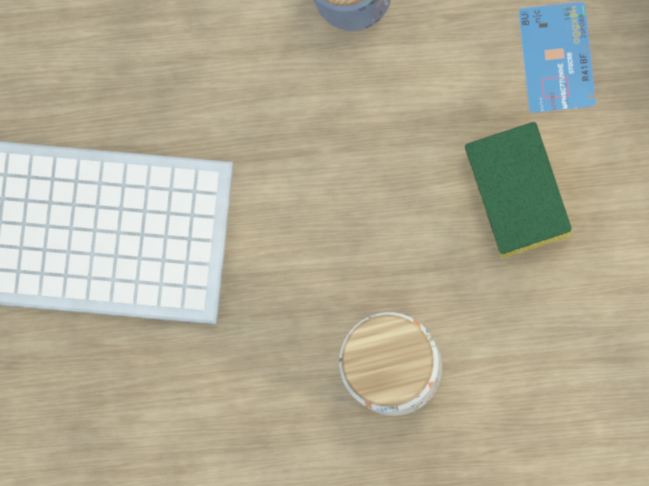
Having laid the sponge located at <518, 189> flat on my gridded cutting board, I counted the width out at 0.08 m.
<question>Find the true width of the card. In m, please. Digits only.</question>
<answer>0.07</answer>
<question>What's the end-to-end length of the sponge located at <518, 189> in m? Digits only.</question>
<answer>0.13</answer>
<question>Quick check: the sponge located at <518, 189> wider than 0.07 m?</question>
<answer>yes</answer>
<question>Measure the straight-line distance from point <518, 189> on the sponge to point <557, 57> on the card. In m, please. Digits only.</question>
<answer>0.16</answer>
